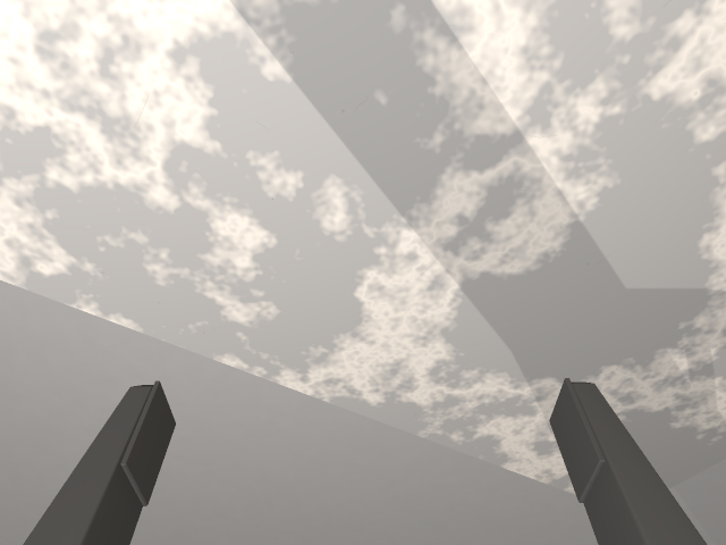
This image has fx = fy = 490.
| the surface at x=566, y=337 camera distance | 51.7 cm |
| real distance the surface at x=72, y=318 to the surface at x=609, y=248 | 143.7 cm |
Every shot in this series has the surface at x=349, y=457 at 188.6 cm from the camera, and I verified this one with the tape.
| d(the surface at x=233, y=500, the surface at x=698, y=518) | 211.7 cm |
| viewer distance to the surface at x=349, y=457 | 188.6 cm |
